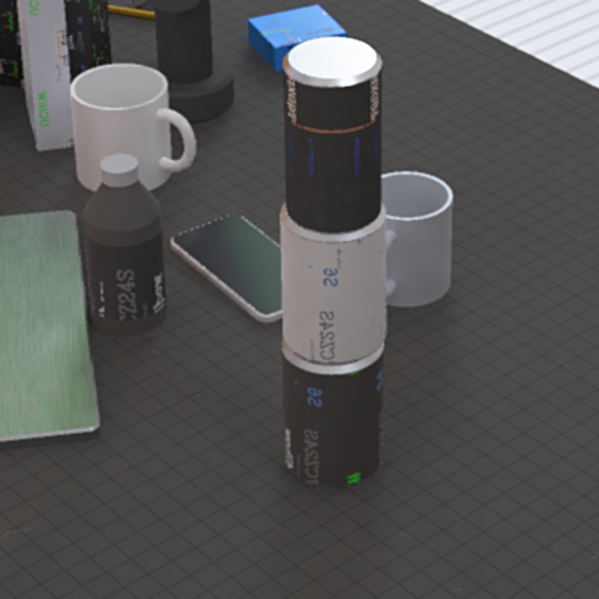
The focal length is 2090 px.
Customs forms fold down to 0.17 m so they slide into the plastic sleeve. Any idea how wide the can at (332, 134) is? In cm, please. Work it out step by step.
Depth ≈ 140.0 cm
Opposite edges: (285, 136), (380, 136)
Apparent size = 380 - 285 = 95 px
True size = depth · apparent size / focal length = 140.0 · 95 / 2090 = 6.4 cm
